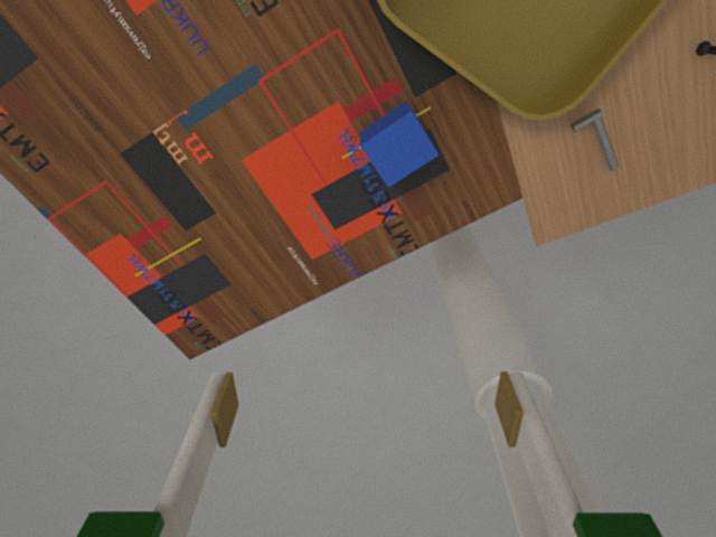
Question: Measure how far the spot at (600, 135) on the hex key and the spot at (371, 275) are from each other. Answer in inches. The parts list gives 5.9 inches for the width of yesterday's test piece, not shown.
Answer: Close to 47 inches.

